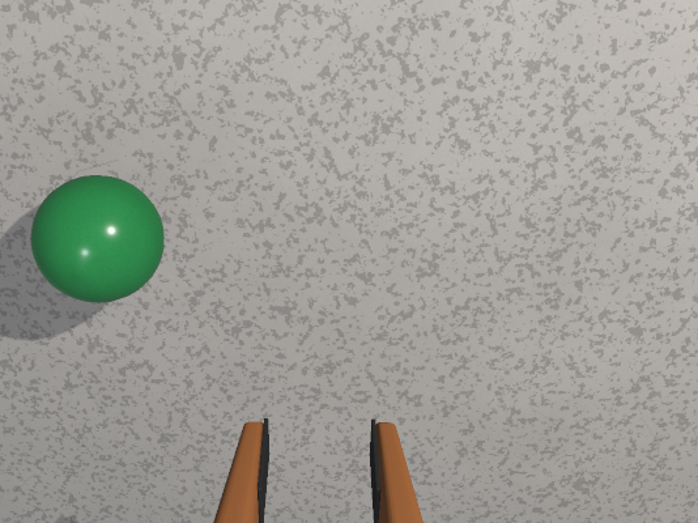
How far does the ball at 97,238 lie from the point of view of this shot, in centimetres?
I'd say 22.4 centimetres.
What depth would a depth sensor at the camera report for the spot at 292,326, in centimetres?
28.5 centimetres or so.
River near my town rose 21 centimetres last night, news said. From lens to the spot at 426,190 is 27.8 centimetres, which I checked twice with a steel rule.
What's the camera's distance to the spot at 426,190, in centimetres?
You said it's 27.8 centimetres.
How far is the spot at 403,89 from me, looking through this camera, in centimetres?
That's 25.9 centimetres.
